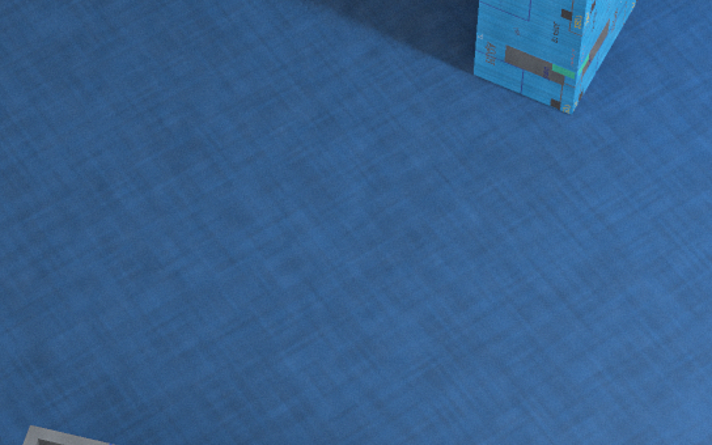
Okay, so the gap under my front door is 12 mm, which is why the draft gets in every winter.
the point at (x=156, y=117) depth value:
1174 mm.
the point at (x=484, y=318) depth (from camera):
1114 mm.
